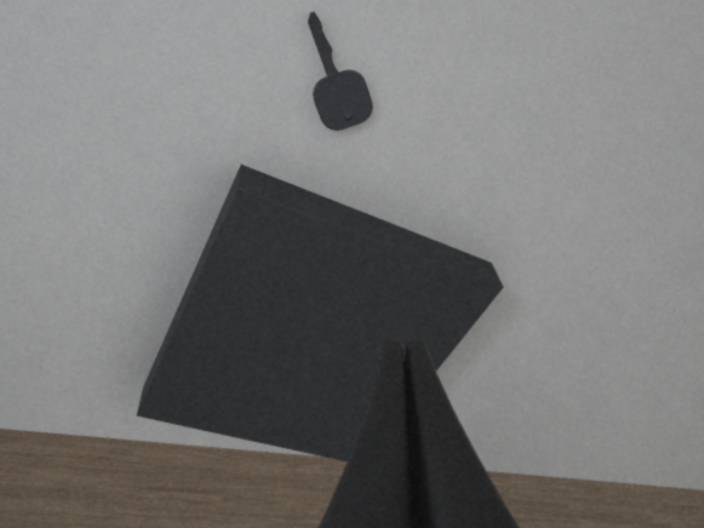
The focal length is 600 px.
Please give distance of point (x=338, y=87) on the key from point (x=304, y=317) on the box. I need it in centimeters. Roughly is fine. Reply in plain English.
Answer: 12 cm or so.
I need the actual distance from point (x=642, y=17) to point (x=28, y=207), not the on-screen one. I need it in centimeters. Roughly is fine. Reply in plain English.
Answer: My estimate is 31 cm.
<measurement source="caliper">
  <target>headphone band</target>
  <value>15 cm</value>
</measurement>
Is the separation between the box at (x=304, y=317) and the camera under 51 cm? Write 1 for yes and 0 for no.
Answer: 1
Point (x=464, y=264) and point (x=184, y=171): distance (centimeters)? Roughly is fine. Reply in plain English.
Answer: Around 16 cm.
